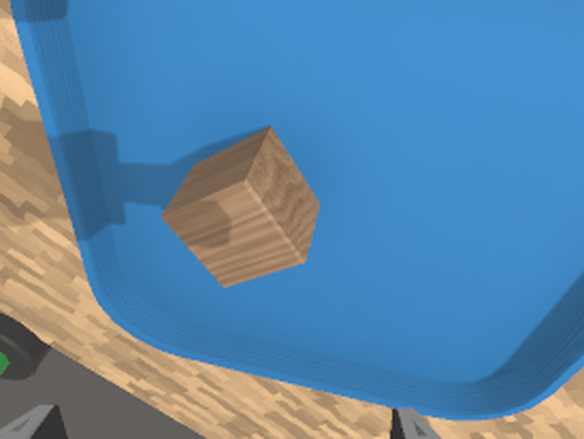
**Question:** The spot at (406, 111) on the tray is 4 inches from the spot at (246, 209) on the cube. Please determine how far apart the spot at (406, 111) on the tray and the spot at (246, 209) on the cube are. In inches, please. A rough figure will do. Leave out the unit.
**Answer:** 4

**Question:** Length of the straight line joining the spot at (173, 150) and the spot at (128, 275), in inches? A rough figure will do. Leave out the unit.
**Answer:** 6

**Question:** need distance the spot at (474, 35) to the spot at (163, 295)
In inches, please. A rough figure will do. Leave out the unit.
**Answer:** 12

